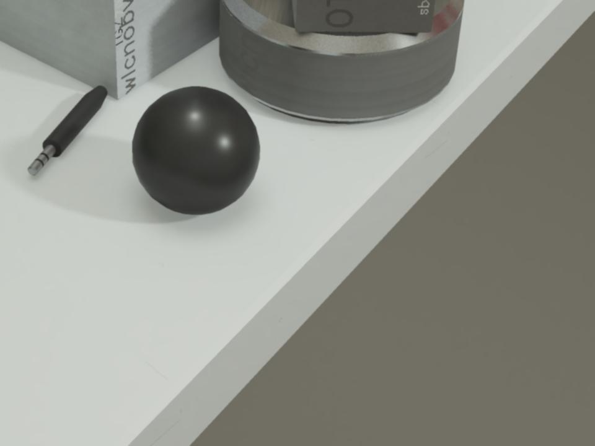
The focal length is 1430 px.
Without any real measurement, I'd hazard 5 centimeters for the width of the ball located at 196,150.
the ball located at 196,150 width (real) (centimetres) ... 4
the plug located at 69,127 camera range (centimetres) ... 47
